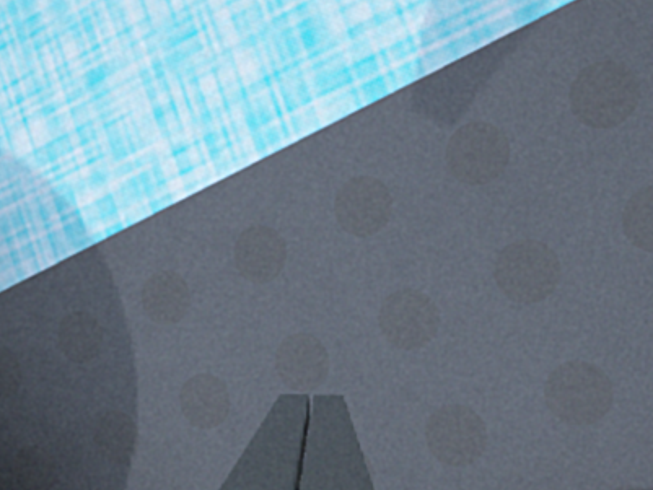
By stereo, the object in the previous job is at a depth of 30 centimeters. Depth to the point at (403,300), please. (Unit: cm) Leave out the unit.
16.2

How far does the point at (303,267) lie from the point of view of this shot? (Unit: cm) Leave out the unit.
17.1

